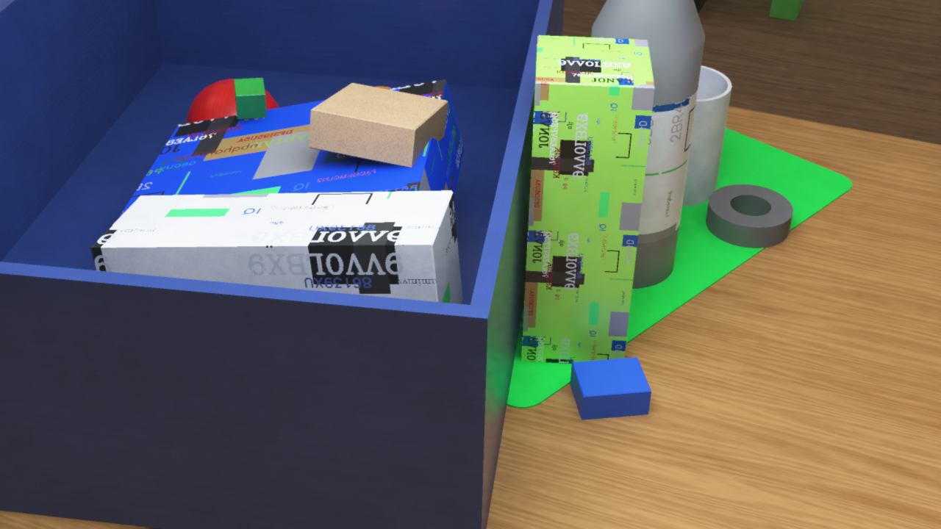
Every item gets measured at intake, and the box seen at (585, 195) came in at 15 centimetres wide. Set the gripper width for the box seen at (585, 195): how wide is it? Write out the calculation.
Actual size = 15.0 cm, as given
Answer: 15.0 cm
